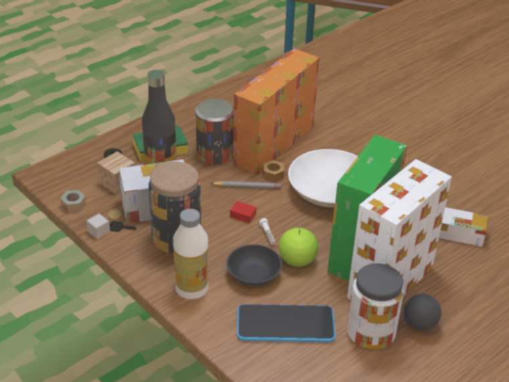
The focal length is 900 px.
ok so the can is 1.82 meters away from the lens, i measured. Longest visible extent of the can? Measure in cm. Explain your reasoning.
Distance ≈ 182.0 cm (your figure)
Edges: (214, 99), (214, 165)
Size in the image = 165 - 99 = 66 px
True size = distance × size in the image / focal length = 182.0 × 66 / 900 = 13.3 cm
